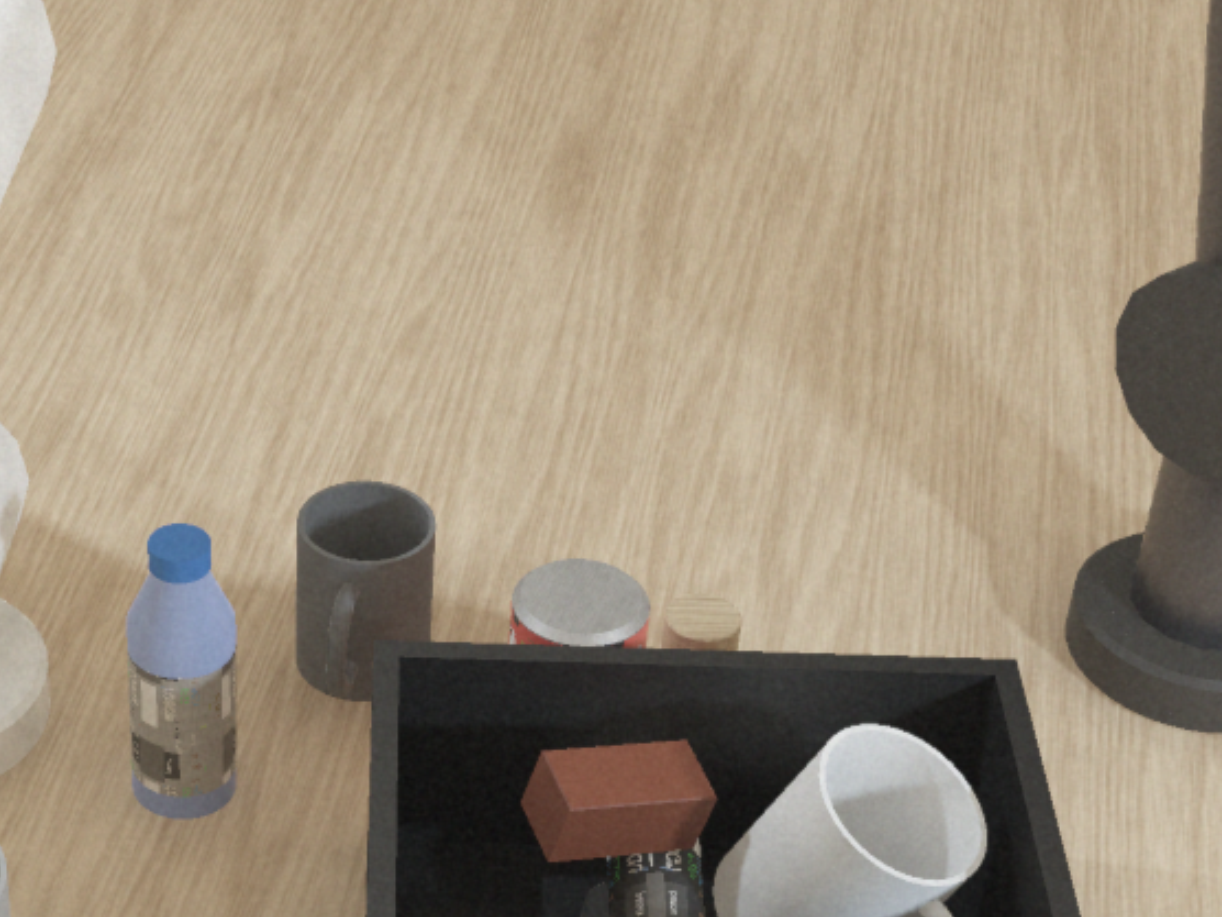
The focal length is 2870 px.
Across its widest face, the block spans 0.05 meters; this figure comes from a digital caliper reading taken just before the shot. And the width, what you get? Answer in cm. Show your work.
Actual span = 5.0 cm, as given
There's nothing to calculate: the width is 5.0 cm.
